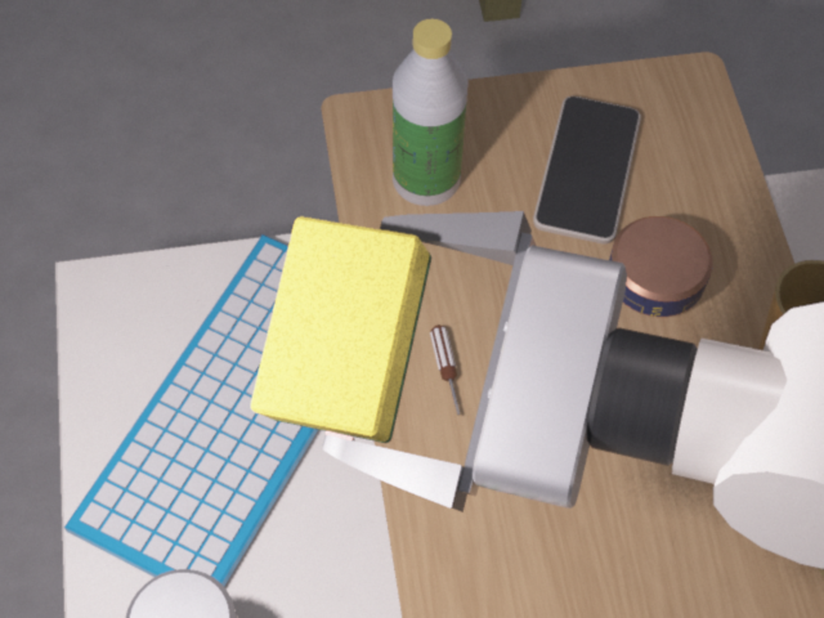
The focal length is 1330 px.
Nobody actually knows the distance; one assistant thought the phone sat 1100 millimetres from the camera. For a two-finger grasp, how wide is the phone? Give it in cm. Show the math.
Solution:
Distance ≈ 119.8 cm
Endpoints: (548, 160), (628, 178)
Apparent span = √((628 - 548)² + (178 - 160)²) = 82 px
True span = distance · apparent span / focal length = 119.8 · 82 / 1330 = 7.4 cm
